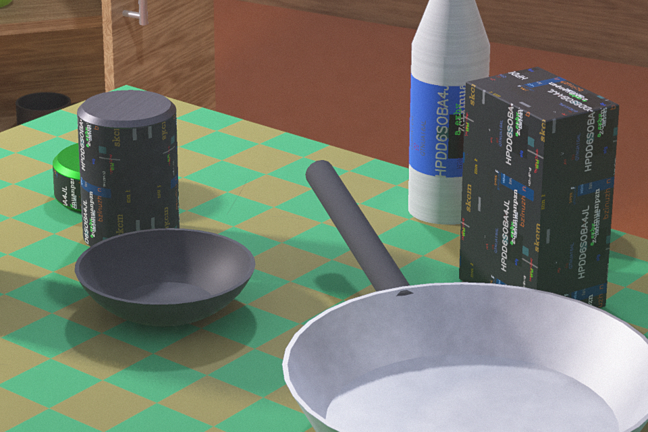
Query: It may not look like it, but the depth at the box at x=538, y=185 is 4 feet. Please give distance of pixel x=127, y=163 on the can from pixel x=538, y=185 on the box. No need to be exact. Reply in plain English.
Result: Straight line: 1 foot.
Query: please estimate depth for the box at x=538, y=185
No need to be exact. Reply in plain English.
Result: That's 4 feet.
